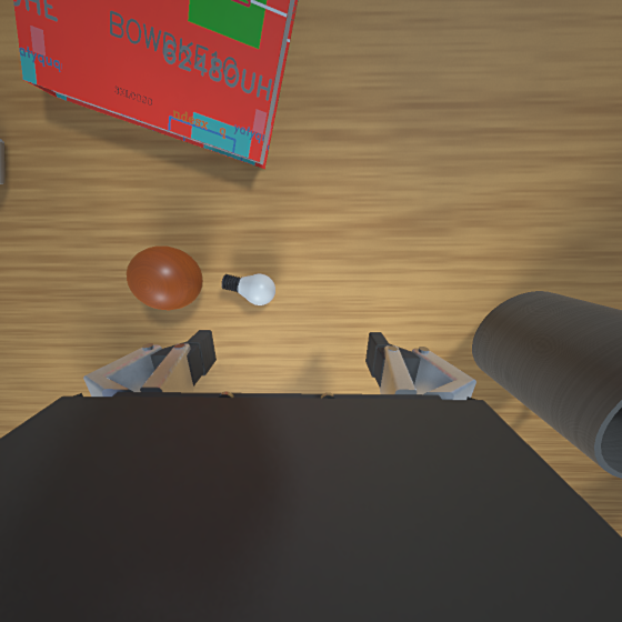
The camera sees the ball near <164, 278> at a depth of 12.7 cm.
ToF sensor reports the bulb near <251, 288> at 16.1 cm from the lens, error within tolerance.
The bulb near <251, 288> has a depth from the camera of 16.1 cm.
